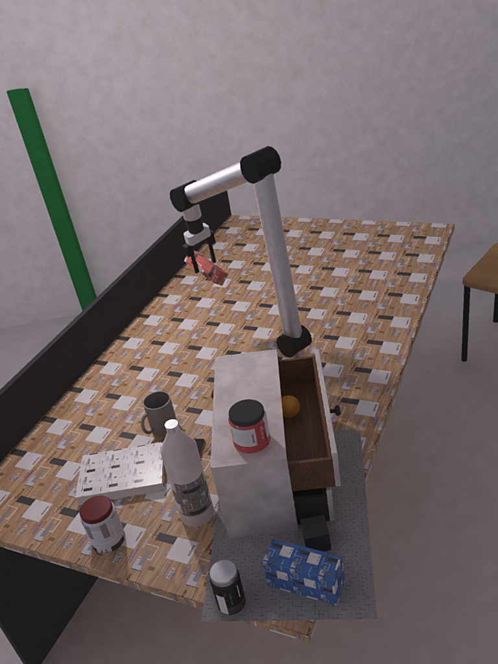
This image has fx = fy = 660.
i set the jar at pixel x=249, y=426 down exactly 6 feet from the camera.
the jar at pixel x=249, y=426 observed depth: 6 feet
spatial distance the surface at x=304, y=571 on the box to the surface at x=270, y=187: 4 feet
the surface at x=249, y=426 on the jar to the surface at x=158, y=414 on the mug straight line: 2 feet
